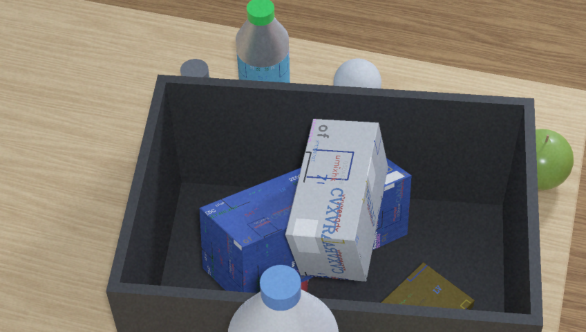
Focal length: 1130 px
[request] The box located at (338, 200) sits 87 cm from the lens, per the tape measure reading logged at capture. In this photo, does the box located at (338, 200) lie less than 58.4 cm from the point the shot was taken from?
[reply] No
